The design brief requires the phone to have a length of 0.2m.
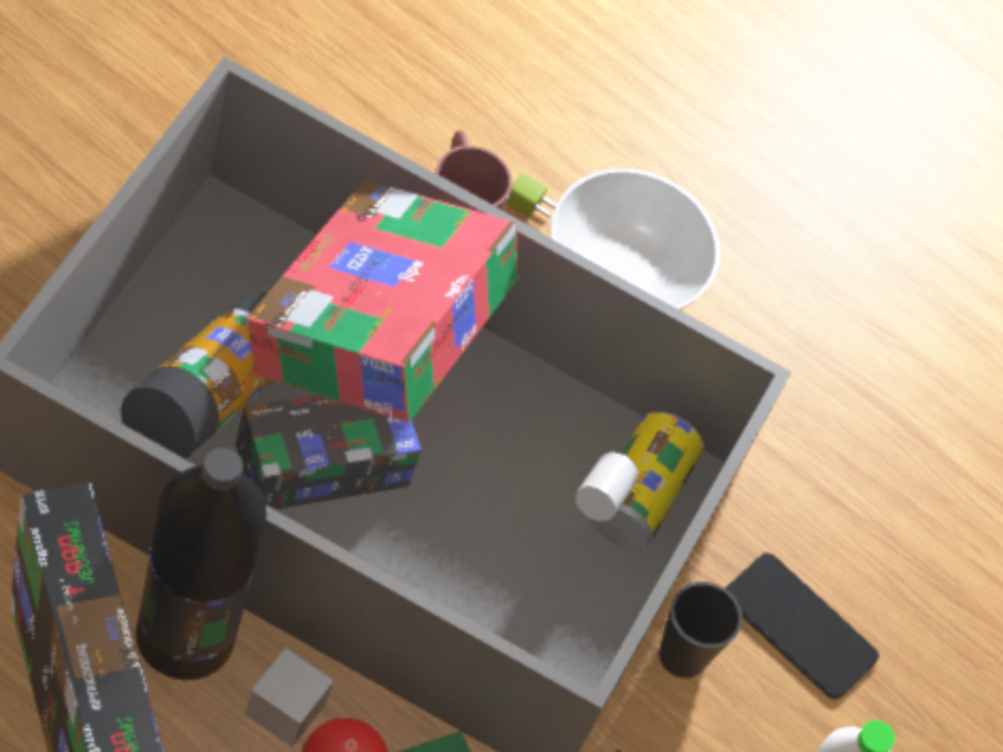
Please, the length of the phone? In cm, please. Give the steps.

Depth ≈ 261.2 cm
Edge pixels: (743, 572), (857, 678)
Size in the image = sqrt((857 - 743)^2 + (678 - 572)^2) = 156 px
Focal length ≈ 2780 px
True size = depth * size in the image / focal length = 261.2 * 156 / 2780 = 14.7 cm
